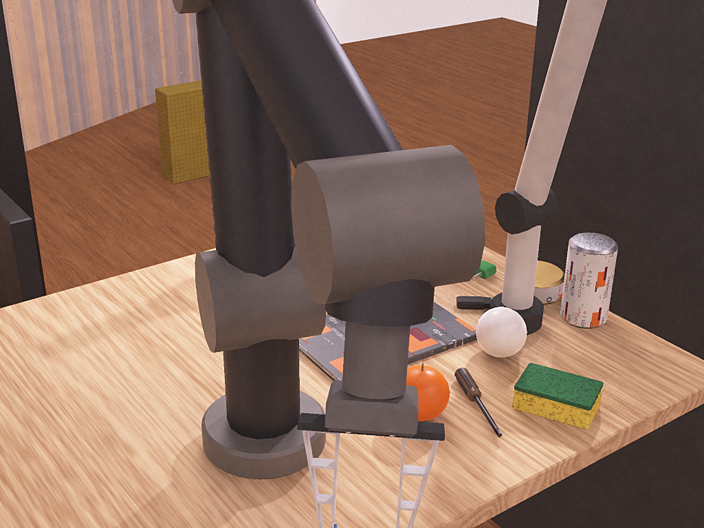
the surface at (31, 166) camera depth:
4497 mm
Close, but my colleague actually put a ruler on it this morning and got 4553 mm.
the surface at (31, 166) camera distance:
4553 mm
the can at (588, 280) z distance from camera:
1328 mm
